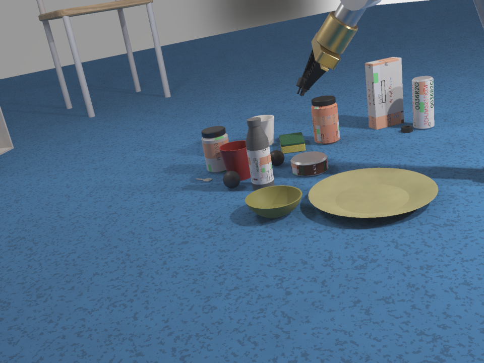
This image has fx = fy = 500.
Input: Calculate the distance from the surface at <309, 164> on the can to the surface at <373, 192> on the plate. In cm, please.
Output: That's roughly 18 centimeters.
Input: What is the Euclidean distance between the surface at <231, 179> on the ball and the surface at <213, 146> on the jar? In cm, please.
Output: About 14.1 centimeters apart.
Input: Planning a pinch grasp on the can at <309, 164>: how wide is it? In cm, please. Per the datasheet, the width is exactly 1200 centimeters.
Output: Roughly 8.3 centimeters. The 1200 centimeters figure must have the wrong number or unit.
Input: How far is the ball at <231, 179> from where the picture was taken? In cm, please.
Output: I'd say 111.5 centimeters.
